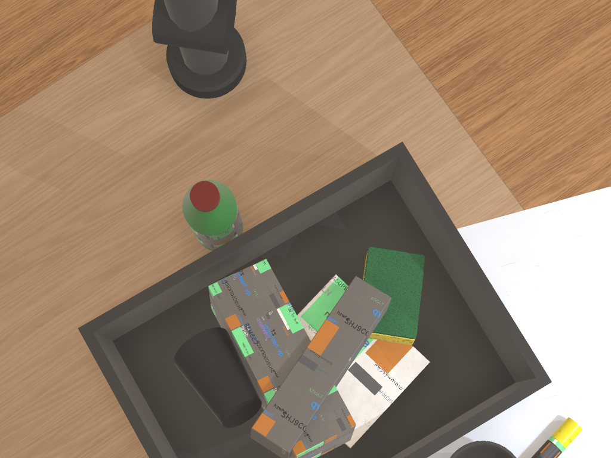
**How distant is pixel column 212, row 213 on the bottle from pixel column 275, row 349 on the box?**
The distance is about 155 millimetres.

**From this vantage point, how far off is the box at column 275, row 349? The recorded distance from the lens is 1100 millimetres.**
The camera is 1100 millimetres from the box at column 275, row 349.

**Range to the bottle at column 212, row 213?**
That's 1102 millimetres.

